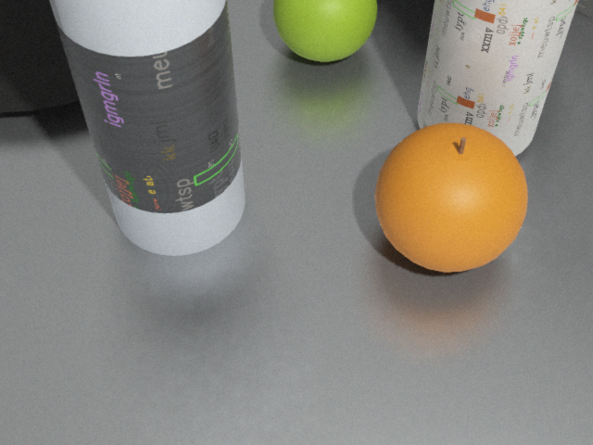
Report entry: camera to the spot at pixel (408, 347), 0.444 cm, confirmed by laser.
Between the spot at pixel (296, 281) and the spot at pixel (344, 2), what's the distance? roughly 0.175 meters
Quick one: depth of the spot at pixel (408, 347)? About 0.444 meters, going by the photo. Is 0.444 cm a typo?
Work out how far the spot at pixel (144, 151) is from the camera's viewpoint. Roughly 0.405 meters.
